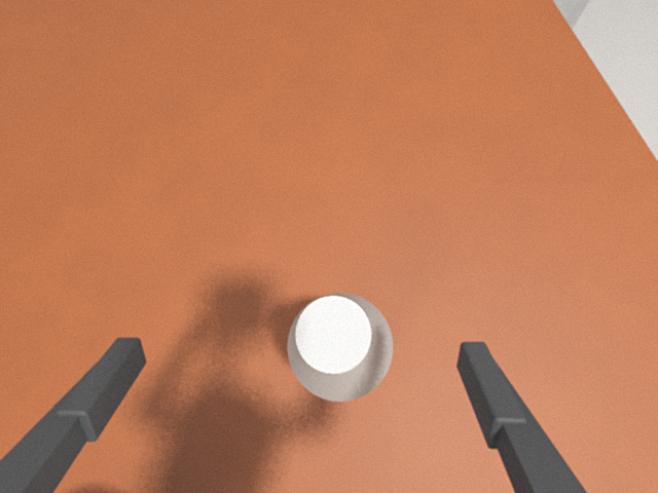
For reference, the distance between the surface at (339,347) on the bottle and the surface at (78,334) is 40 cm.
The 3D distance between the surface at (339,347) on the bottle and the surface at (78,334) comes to 40 cm.
